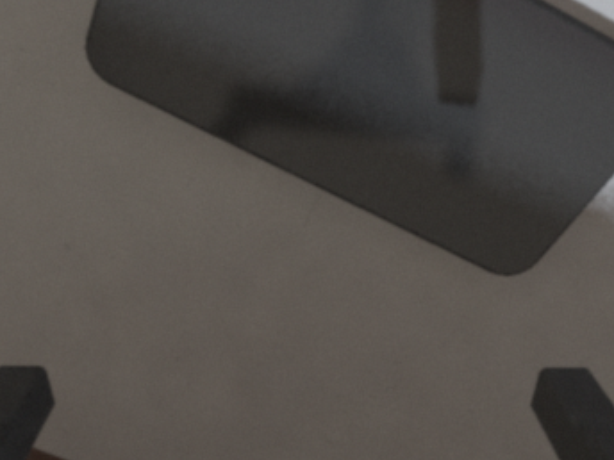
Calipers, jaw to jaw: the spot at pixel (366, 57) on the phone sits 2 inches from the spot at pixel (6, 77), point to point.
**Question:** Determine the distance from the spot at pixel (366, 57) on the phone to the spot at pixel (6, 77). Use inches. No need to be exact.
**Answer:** 2 inches

